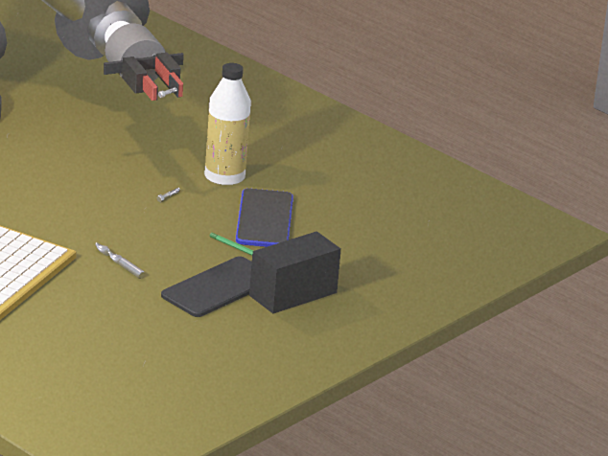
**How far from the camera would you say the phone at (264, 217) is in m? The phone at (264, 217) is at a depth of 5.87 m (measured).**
5.87 m.

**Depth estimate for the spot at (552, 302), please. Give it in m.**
7.95 m.

